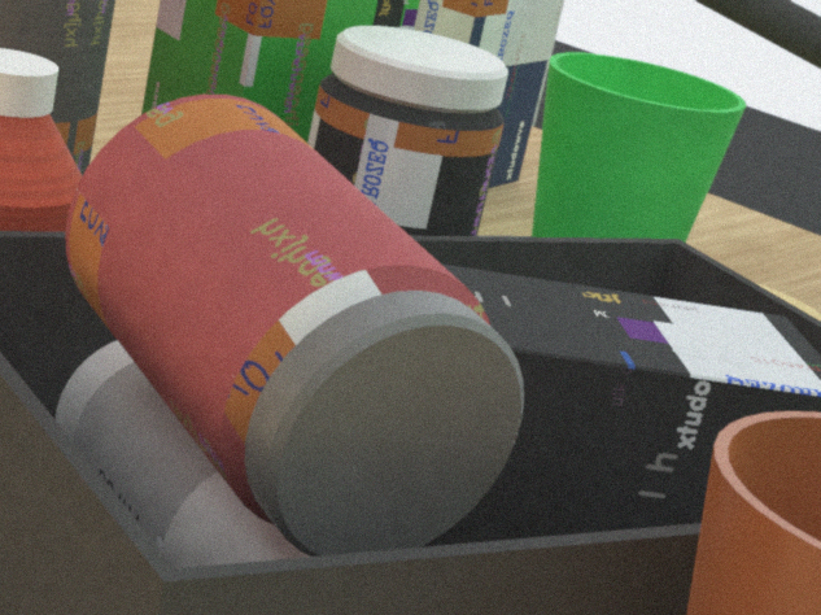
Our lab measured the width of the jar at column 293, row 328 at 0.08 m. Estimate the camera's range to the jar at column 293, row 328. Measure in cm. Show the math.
True size = 8.0 cm, as given
Edges: (174, 414), (407, 235)
Size in the image = √((407 − 174)² + (414 − 235)²) = 294 px
Focal length ≈ 1850 px
Distance from the camera = focal length × true size ÷ size in the image = 1850 × 8.0 ÷ 294 = 50.3 cm
